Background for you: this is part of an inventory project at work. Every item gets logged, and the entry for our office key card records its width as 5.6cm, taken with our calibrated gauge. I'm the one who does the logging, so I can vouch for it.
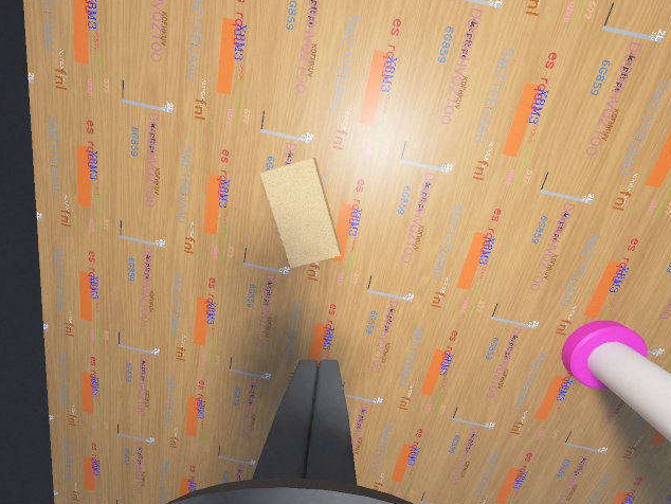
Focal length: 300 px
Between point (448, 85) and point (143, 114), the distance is 35cm.
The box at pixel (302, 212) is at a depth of 34.5cm.
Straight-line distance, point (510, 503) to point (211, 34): 76.5cm.
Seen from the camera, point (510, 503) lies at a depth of 46.8cm.
